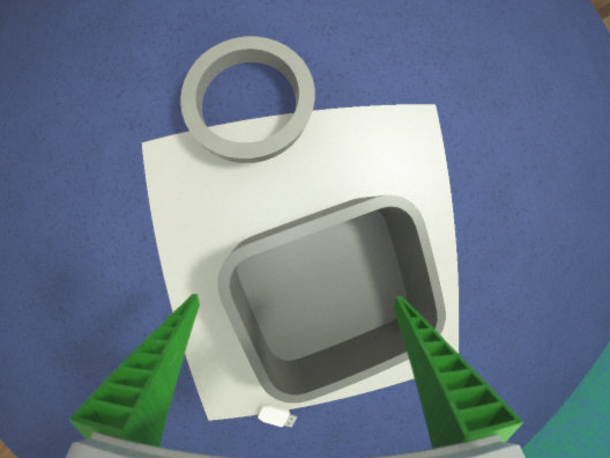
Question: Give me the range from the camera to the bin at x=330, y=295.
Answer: around 24.9 cm

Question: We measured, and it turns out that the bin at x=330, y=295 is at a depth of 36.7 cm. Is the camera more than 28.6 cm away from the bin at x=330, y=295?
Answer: yes

